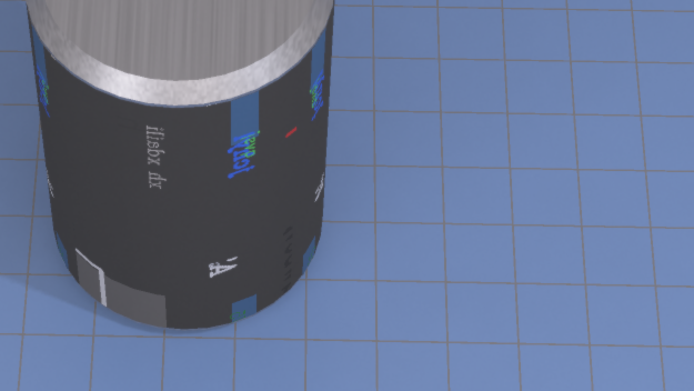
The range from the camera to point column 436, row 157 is 66.9 centimeters.
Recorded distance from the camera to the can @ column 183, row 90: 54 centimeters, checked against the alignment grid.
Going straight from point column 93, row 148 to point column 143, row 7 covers 3.8 centimeters.
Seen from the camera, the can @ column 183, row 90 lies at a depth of 54 centimeters.
